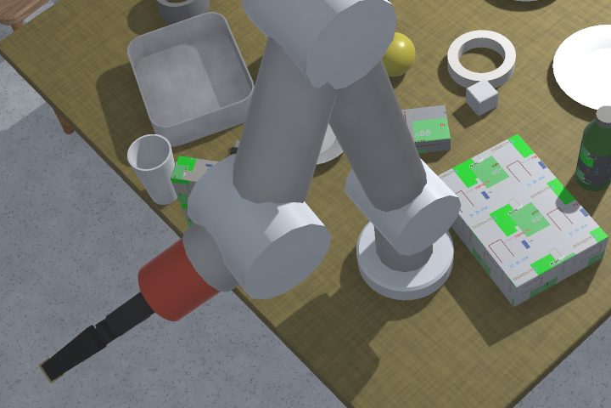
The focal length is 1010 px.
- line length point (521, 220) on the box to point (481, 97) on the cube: 0.25 m
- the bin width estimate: 0.19 m
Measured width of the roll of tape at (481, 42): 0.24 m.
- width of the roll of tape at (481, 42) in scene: 0.24 m
